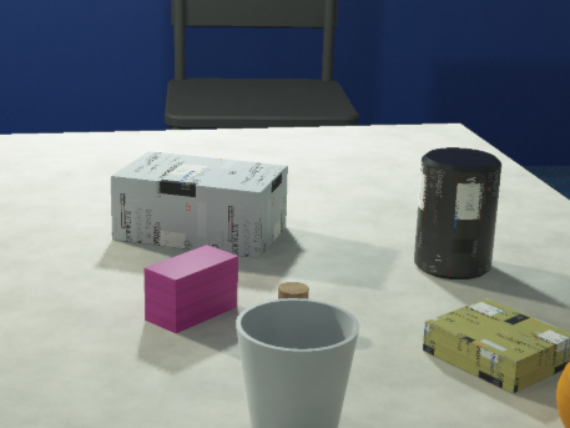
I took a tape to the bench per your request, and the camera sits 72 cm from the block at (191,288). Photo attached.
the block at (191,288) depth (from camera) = 72 cm
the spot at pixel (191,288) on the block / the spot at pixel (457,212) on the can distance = 22.1 cm
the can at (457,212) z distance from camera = 80.4 cm
